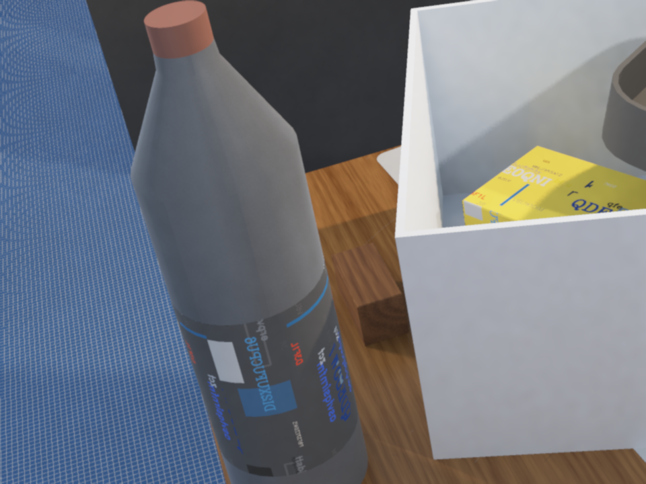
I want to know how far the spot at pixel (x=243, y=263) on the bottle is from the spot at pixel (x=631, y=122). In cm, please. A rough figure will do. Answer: 27
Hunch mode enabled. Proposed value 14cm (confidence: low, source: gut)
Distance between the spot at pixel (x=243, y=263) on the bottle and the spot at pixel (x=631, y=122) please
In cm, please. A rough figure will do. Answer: 27
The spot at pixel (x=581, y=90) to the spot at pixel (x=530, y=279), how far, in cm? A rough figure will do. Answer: 30
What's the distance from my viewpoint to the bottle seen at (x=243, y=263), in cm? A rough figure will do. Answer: 55
